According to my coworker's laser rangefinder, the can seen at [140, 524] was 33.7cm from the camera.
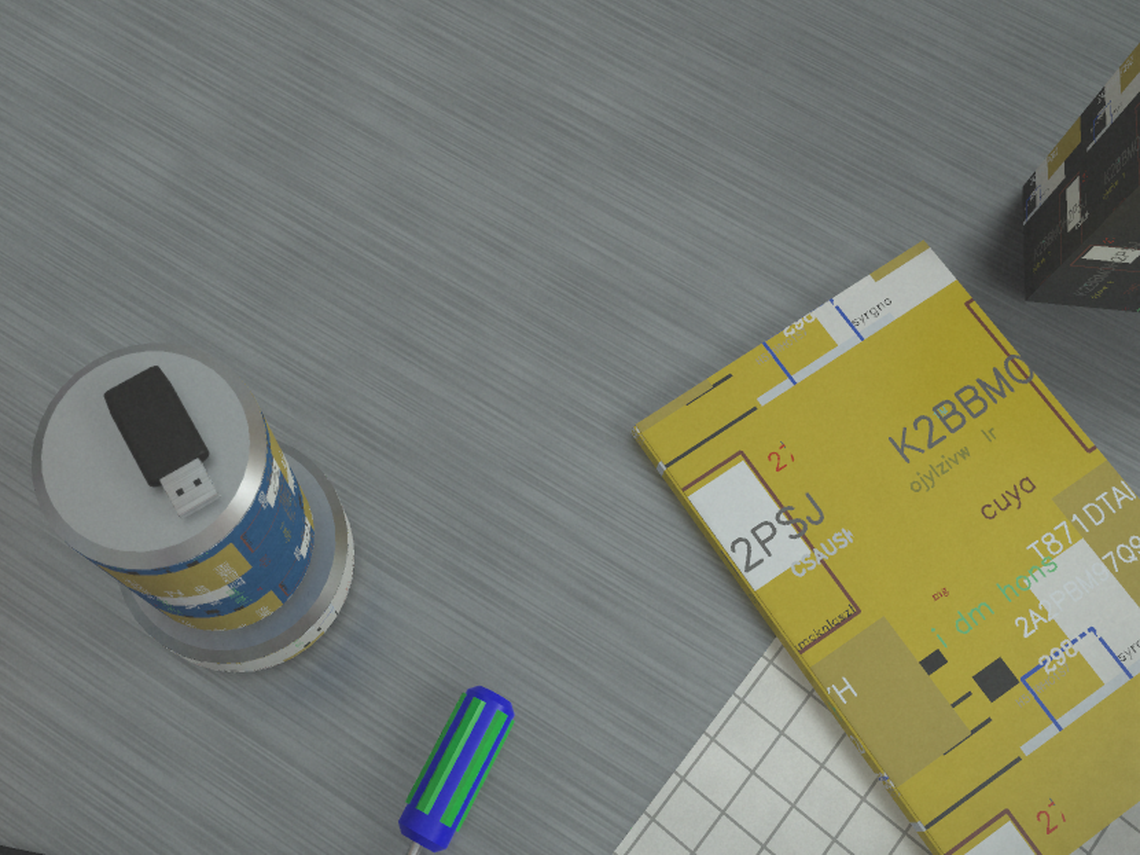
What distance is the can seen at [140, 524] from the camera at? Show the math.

Distance = 33.7 cm, as given
So the depth is 33.7 cm.
